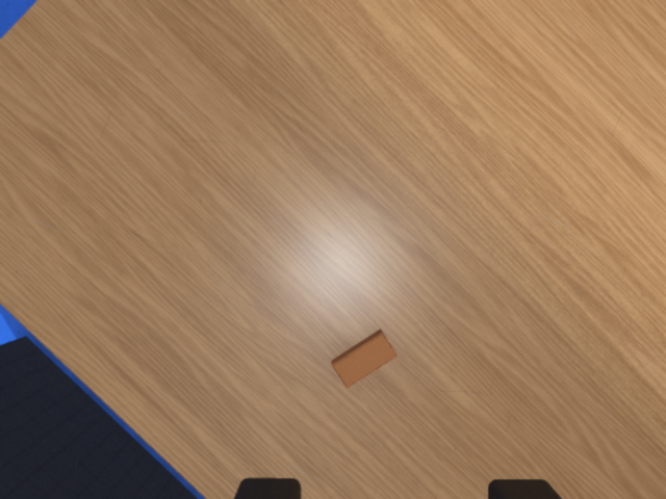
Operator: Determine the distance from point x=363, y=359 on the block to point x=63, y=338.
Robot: The vector from point x=363, y=359 on the block to point x=63, y=338 has a length of 21.8 centimeters.
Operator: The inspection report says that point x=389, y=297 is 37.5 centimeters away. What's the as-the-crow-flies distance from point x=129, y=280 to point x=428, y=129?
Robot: The direct distance between point x=129, y=280 and point x=428, y=129 works out to 23.6 centimeters.
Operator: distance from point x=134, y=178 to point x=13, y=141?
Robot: The direct distance between point x=134, y=178 and point x=13, y=141 works out to 8.8 centimeters.
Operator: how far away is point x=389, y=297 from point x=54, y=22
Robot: Taking depth into account, point x=54, y=22 and point x=389, y=297 are 30.2 centimeters apart.
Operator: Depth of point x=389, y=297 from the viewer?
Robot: The distance between the lens and point x=389, y=297 is 37.5 centimeters.
